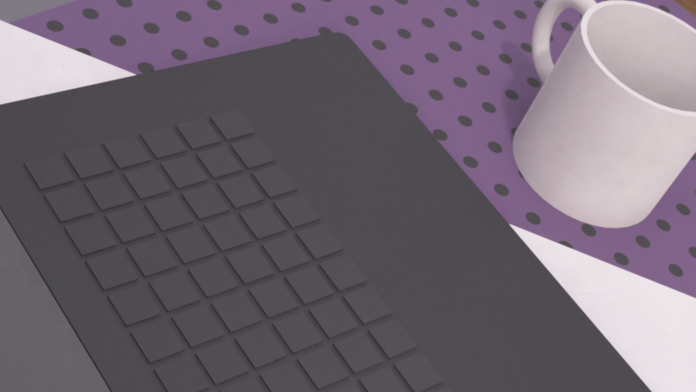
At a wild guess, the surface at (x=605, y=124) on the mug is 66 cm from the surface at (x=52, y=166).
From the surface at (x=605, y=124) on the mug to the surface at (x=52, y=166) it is 26 cm.
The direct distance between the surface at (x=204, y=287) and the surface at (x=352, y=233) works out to 8 cm.
